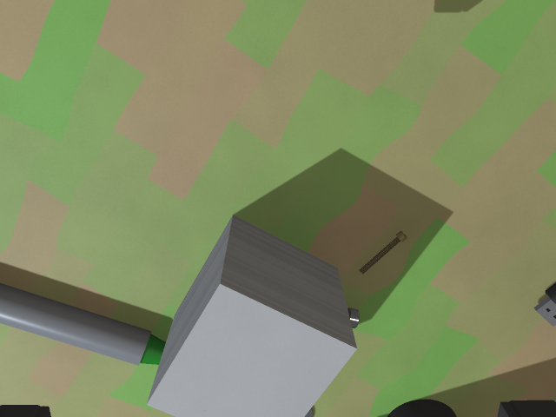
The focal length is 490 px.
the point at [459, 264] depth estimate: 23.7 centimeters.
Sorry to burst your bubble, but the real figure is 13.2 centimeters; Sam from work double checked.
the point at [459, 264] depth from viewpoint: 13.2 centimeters.
